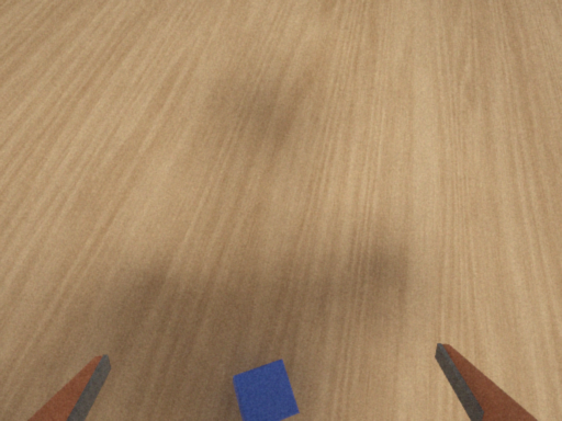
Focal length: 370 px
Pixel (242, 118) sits 23 cm from the camera.
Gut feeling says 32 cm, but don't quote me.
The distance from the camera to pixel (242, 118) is 23 cm.
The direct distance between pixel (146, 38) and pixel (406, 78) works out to 19 cm.
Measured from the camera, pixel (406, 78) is 27 cm away.
